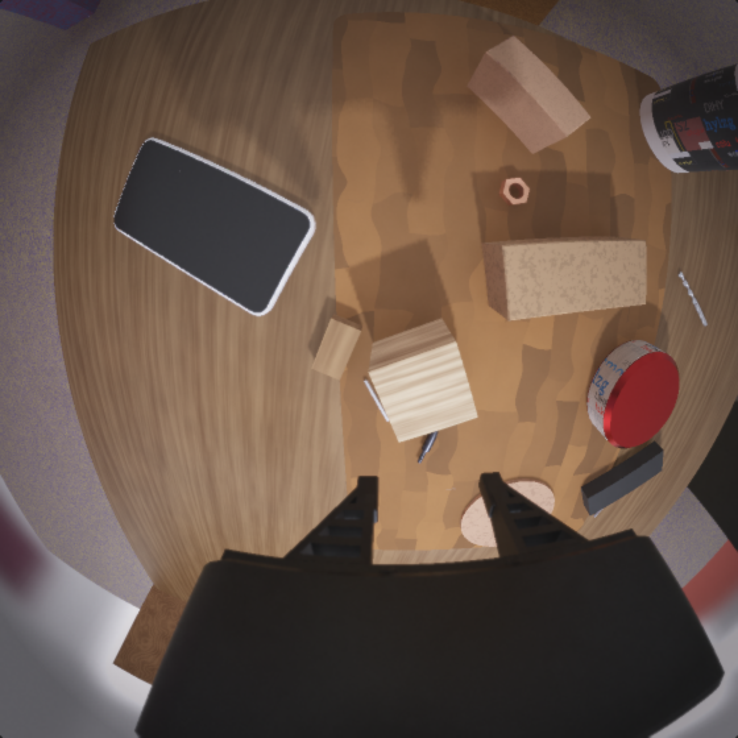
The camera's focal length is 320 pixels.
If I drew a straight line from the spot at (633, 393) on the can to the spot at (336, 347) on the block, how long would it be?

Approximately 215 mm.

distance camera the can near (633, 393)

Approximately 178 mm.

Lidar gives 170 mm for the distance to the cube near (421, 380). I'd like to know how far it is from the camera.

170 mm.

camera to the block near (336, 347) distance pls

Approximately 205 mm.

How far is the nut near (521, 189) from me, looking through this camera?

Approximately 163 mm.

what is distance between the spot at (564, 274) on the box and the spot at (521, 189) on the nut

Approximately 63 mm.

